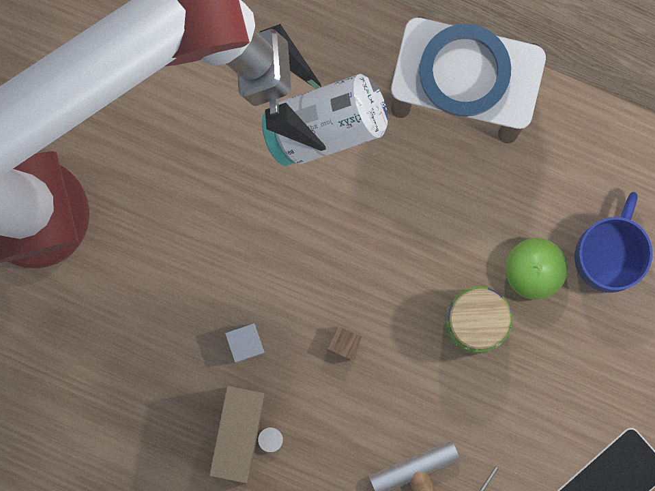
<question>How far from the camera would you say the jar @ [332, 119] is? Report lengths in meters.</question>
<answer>4.01</answer>
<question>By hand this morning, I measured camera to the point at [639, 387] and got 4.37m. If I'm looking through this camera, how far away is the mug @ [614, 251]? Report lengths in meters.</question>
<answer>4.37</answer>
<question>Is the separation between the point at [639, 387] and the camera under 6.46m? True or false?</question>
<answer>True.</answer>
